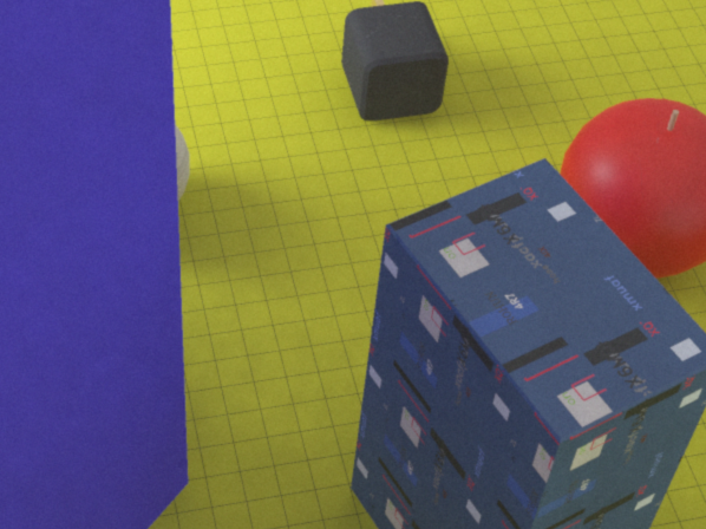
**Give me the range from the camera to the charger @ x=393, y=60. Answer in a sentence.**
The z-distance from the camera to the charger @ x=393, y=60 is 68.9 cm.

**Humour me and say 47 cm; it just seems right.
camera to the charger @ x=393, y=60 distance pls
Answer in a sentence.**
The distance from the camera to the charger @ x=393, y=60 is 68.9 cm.

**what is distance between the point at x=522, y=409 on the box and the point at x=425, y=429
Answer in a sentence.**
In the real scene, the point at x=522, y=409 on the box and the point at x=425, y=429 are separated by 7.5 cm, point to point.

